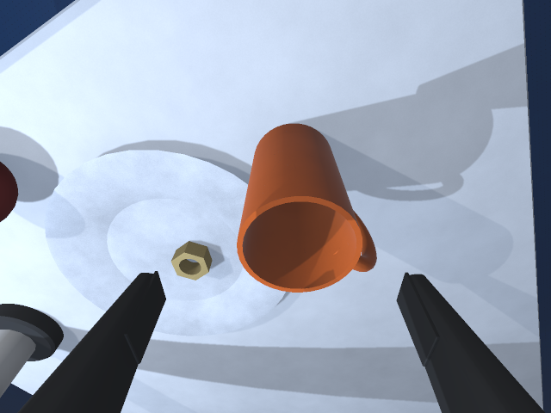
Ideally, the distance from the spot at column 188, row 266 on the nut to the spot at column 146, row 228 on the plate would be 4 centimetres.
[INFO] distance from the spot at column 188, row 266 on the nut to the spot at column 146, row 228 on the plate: 6 centimetres
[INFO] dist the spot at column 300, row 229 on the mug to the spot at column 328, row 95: 10 centimetres
